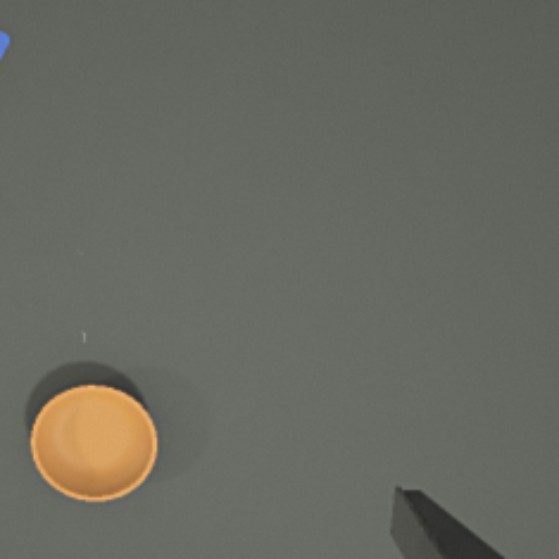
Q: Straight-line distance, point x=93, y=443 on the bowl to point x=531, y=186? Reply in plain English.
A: The distance is about 330mm.
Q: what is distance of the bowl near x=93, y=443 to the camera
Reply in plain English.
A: 393mm.
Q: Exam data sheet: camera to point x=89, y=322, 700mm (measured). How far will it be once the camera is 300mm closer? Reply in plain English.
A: Going by the figure you gave, it's 400mm.
